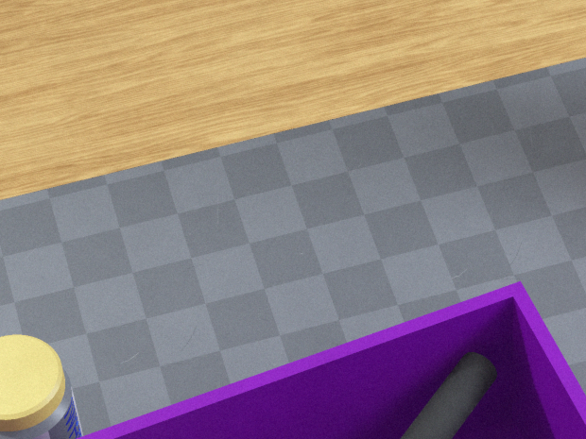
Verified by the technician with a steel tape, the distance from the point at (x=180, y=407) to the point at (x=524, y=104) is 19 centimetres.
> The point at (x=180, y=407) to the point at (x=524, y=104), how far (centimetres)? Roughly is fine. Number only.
19
